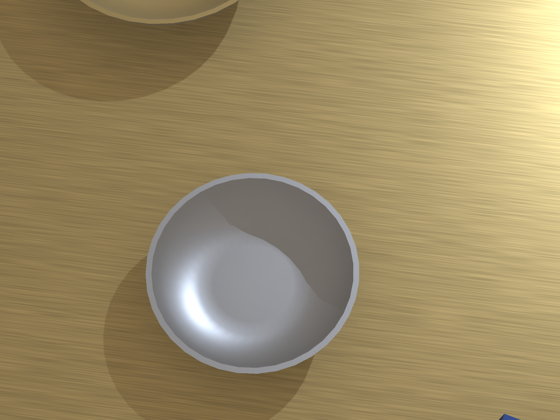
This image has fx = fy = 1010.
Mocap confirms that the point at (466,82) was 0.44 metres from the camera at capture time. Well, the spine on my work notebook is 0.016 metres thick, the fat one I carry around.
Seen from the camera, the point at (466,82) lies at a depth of 0.44 metres.
